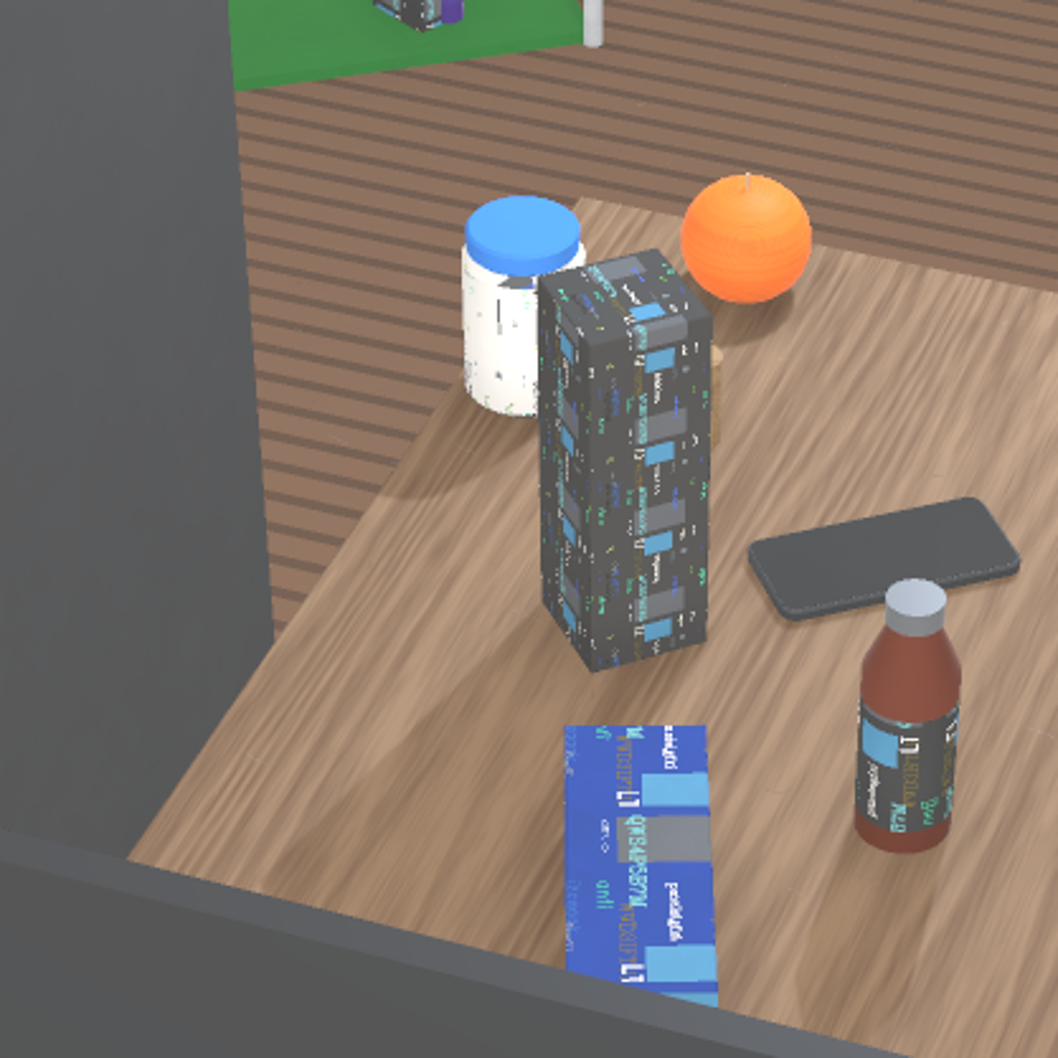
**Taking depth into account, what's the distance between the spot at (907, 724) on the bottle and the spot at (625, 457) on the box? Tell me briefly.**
Roughly 0.21 m in a straight line.

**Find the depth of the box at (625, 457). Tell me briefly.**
The box at (625, 457) sits about 2.05 m away.

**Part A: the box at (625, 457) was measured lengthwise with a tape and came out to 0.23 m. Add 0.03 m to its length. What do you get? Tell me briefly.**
That would be 0.26 m.

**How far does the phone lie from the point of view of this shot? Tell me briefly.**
That's 2.25 m.

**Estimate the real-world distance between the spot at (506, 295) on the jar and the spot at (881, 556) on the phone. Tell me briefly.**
Straight line: 0.27 m.

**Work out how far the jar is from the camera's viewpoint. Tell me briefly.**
The camera is 2.3 m from the jar.

